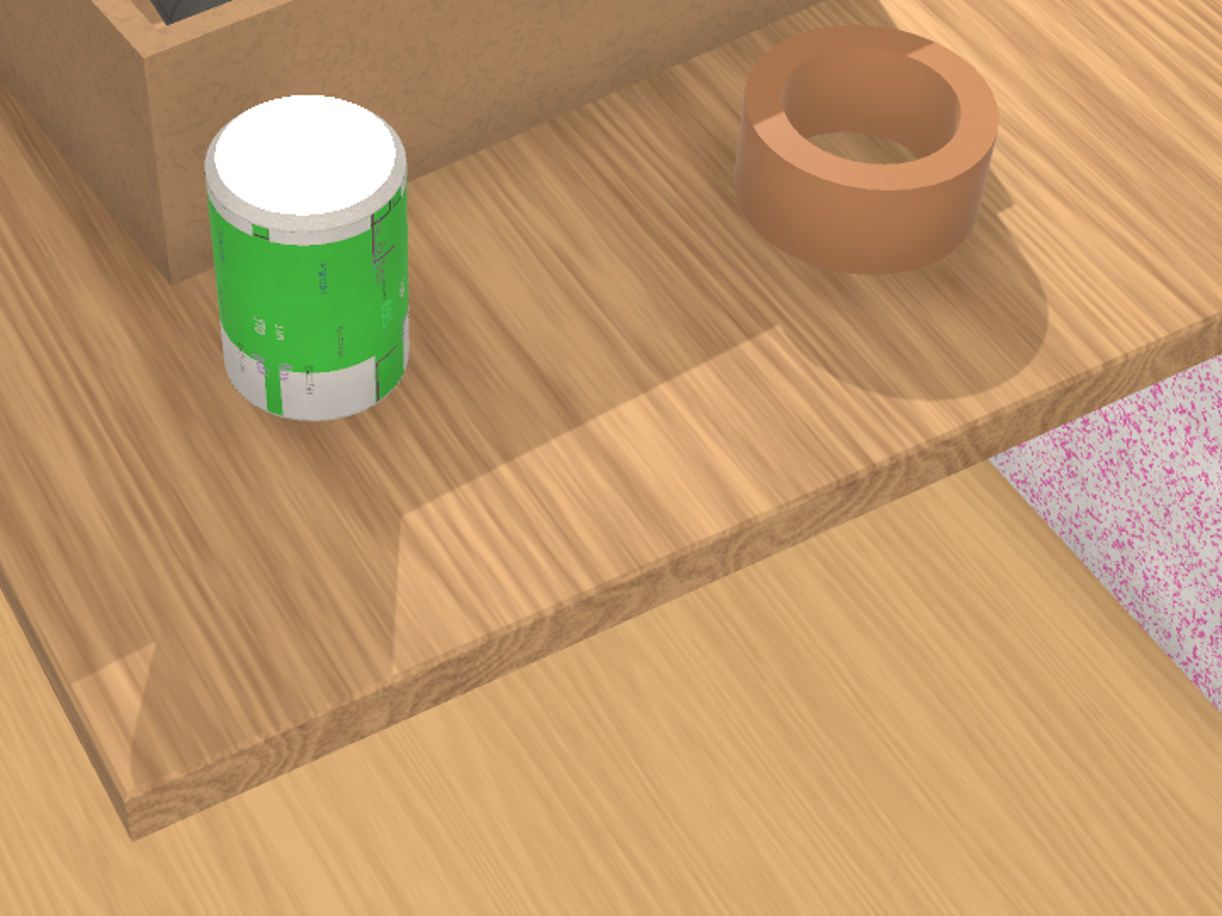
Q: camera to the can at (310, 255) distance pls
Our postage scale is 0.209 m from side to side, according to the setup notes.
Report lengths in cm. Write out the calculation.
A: Actual size ≈ 7.2 cm
Edges: (214, 262), (407, 253)
Size in pixels = √((407 - 214)² + (262 - 253)²) = 193 px
Focal length ≈ 2270 px
Depth = focal length · actual size / size in pixels = 2270 · 7.2 / 193 = 84.7 cm
